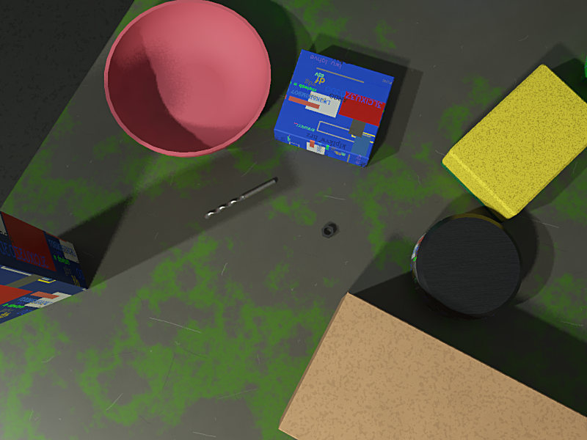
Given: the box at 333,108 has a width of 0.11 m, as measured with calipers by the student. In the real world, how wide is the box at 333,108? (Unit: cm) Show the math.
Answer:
Physical size = 11.0 cm (given)
No estimate is needed, so the answer is 11.0 cm.
